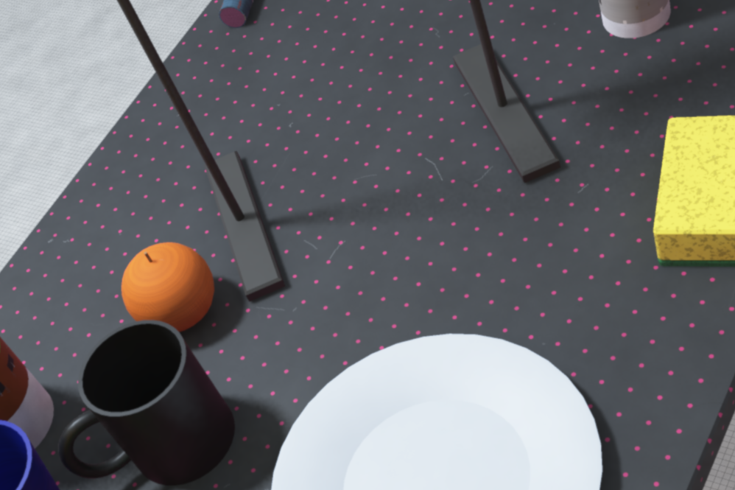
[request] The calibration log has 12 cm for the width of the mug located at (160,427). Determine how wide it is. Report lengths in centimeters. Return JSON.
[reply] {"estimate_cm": 12}
